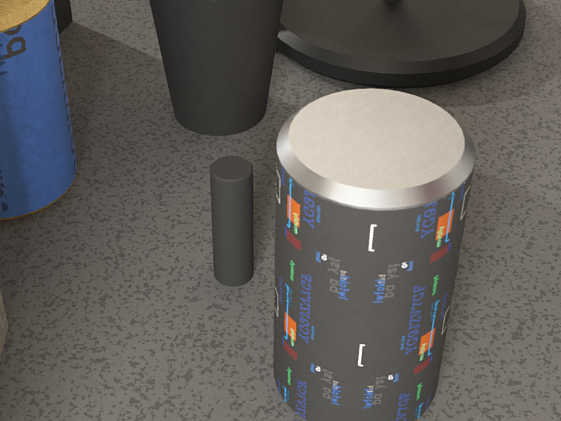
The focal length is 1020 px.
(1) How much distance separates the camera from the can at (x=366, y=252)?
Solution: roughly 33 cm
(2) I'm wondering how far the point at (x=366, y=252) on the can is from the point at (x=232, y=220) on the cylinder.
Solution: roughly 11.4 cm
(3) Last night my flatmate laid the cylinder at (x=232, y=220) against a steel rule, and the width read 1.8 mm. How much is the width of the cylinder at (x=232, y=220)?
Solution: 1.8 mm can't be right. It looks like about 1.8 cm.
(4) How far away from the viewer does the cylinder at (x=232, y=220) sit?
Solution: roughly 43.6 cm
